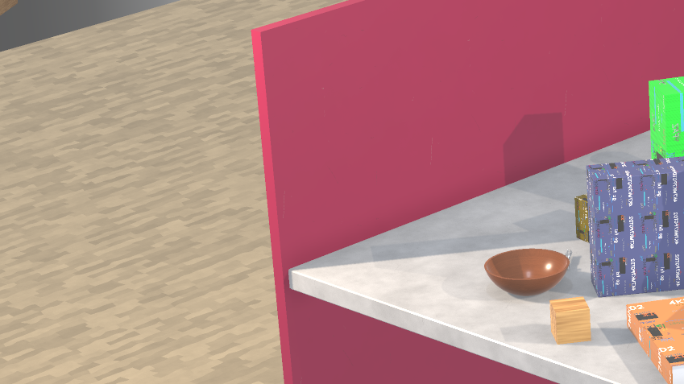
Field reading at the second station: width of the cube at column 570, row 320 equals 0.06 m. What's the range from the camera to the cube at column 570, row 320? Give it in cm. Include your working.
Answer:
Actual size: about 6.0 cm (your figure)
Edge pixels: (551, 322), (590, 318)
Size in pixels = sqrt((590 - 551)^2 + (322 - 318)^2) = 39 px
Focal length: about 2590 px
Distance from the camera = focal length * actual size / size in pixels = 2590 * 6.0 / 39 = 398.5 cm
